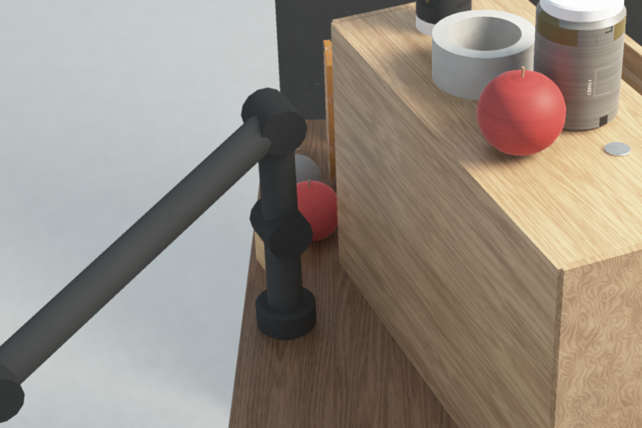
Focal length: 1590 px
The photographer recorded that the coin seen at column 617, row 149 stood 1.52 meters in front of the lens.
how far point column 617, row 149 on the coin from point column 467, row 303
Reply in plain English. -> It comes to 0.21 meters.
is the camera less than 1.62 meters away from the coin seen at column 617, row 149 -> yep
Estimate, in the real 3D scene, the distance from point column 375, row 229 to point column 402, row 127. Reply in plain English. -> 0.19 meters
